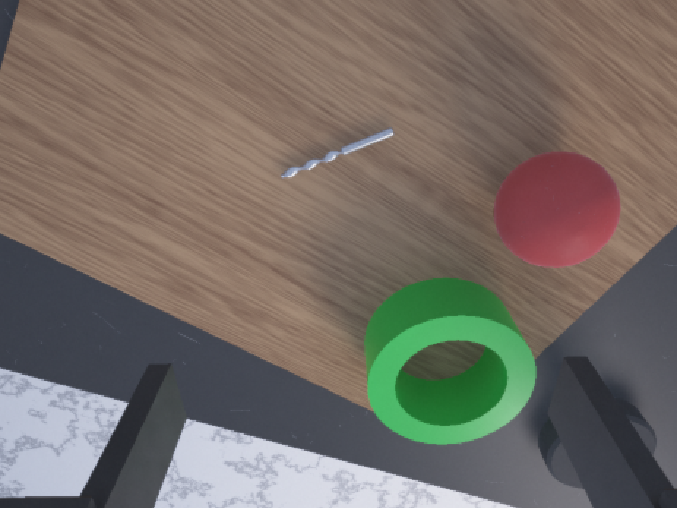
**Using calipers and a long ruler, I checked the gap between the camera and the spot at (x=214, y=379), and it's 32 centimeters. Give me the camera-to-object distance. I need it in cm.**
32

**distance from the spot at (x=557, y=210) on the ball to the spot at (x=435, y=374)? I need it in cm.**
15

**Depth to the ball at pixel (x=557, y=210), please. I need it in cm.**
20

